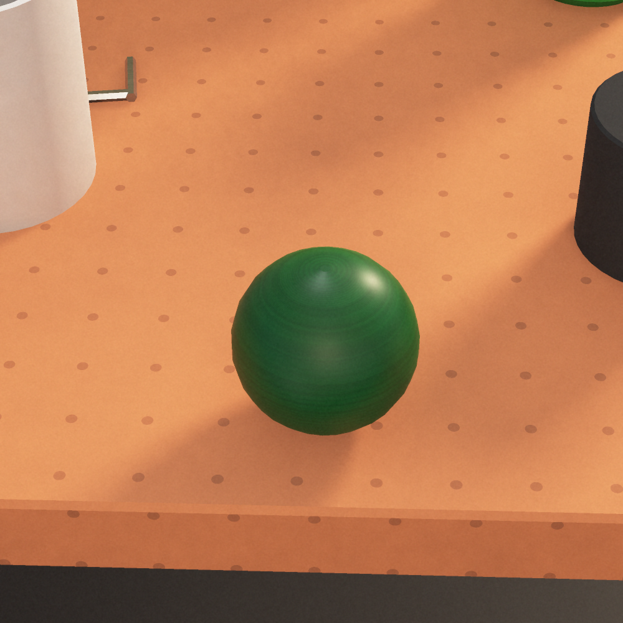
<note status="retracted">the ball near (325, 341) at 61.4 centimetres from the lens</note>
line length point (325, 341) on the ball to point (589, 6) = 28.9 centimetres
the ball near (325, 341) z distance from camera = 44 centimetres
